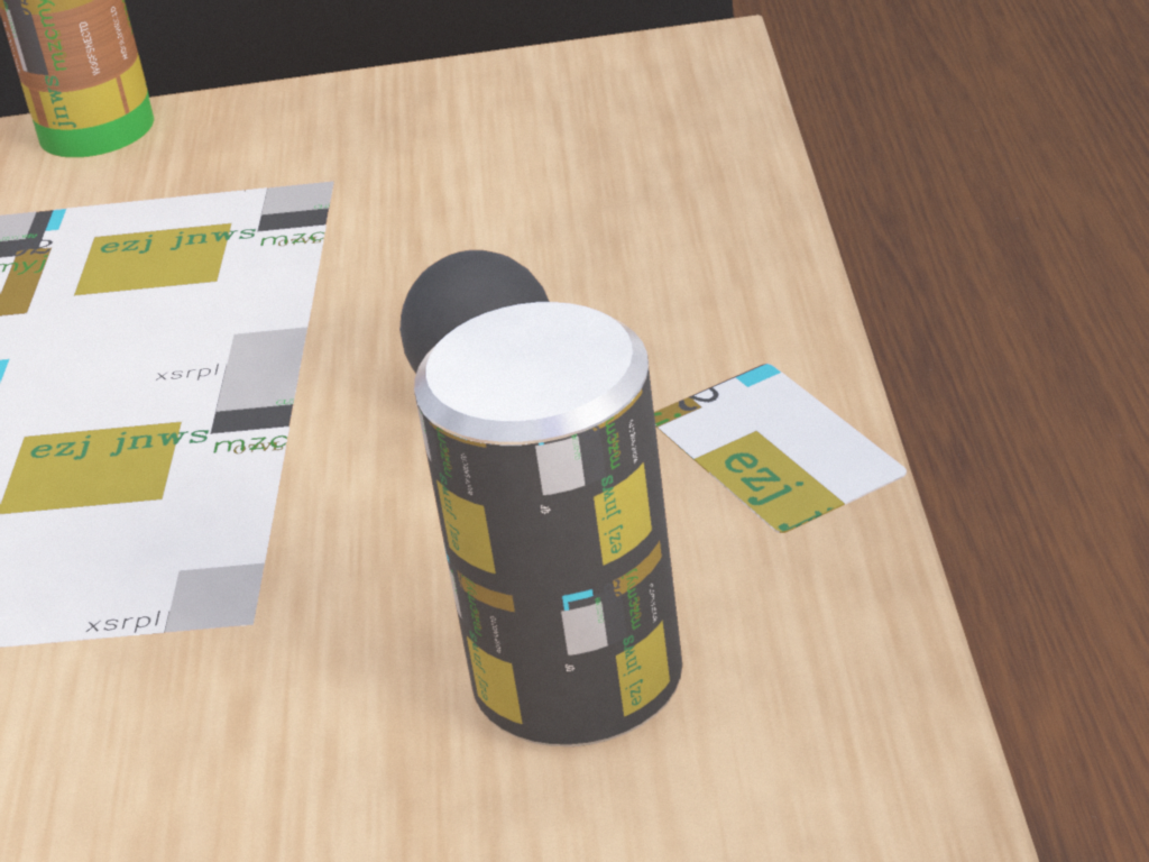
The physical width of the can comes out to 64 millimetres.
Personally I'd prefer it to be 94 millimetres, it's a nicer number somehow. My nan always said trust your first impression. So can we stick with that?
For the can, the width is 64 millimetres.
